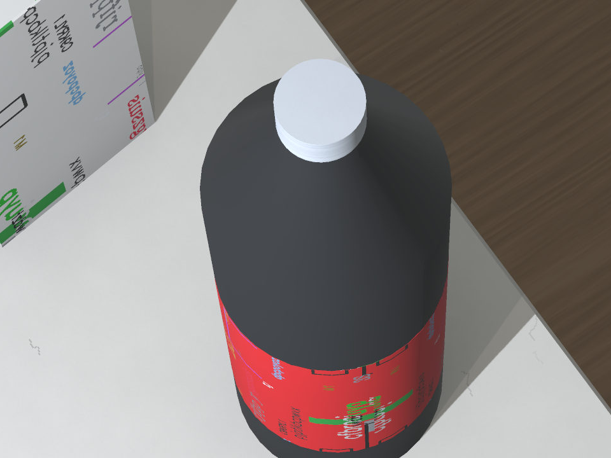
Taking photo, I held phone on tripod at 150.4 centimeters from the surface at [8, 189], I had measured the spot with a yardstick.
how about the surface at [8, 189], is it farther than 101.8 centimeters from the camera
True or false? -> true
